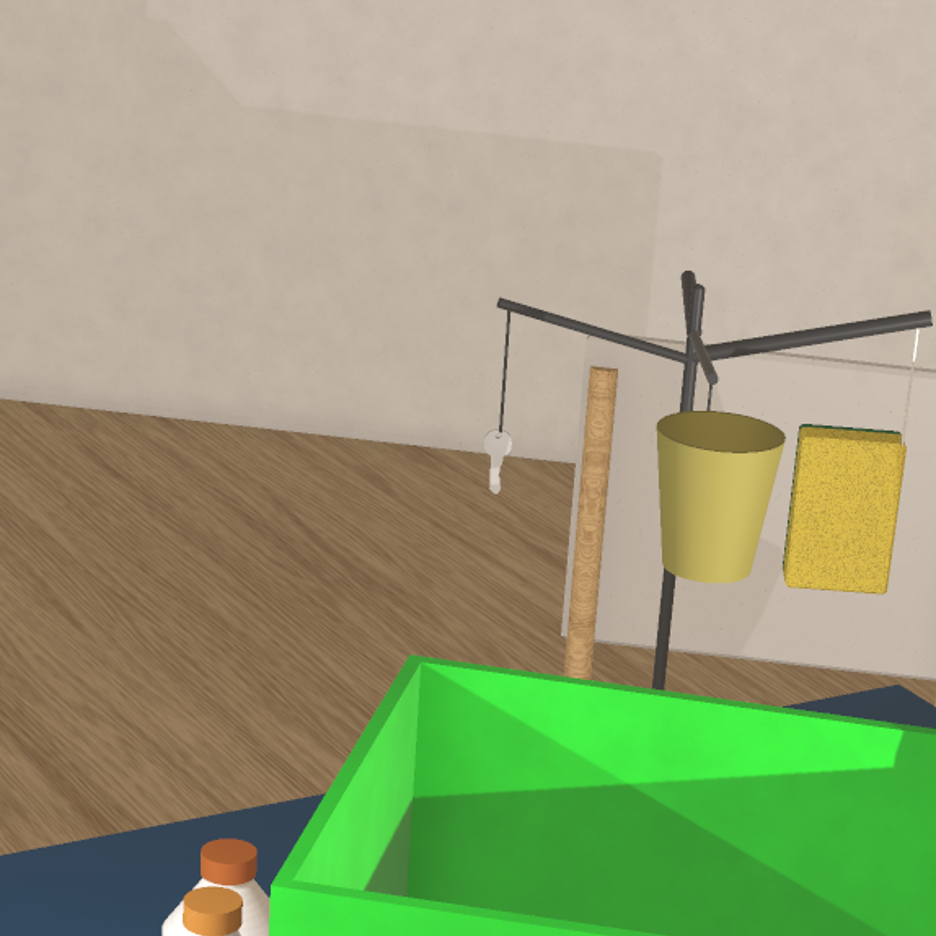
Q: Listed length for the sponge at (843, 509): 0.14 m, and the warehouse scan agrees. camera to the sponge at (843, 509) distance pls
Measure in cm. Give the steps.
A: True size ~ 14.0 cm (your figure)
Endpoints: (834, 589), (854, 427)
Size in pixels = sqrt((854 - 834)**2 + (589 - 427)**2) = 163 px
Focal length ~ 2660 px
Depth = focal length * true size / size in pixels = 2660 * 14.0 / 163 = 228.5 cm
